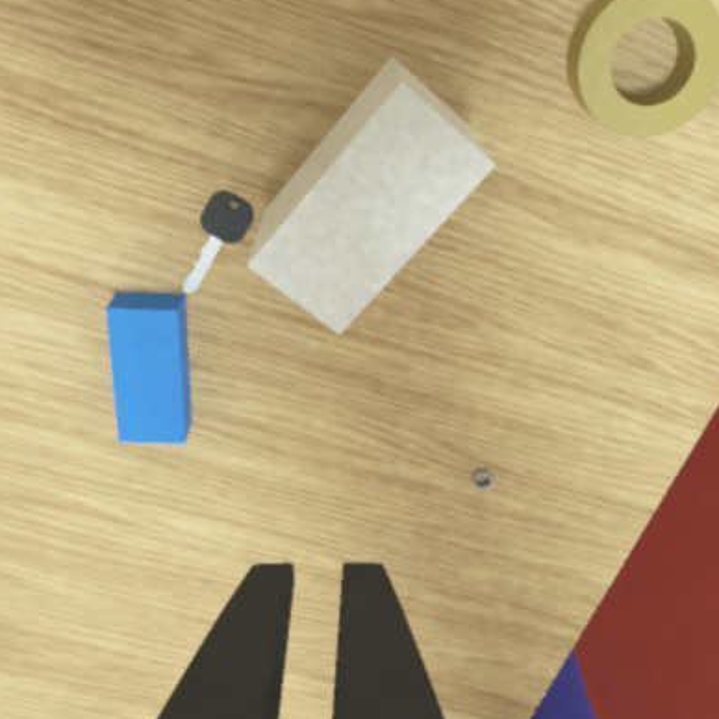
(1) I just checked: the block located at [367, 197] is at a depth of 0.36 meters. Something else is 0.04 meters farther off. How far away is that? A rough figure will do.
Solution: 0.4 meters
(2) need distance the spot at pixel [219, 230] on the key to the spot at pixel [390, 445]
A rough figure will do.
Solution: approx. 0.18 meters
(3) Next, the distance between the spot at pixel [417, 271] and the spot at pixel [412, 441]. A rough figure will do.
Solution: approx. 0.12 meters
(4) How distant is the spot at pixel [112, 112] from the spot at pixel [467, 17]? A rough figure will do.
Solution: approx. 0.19 meters
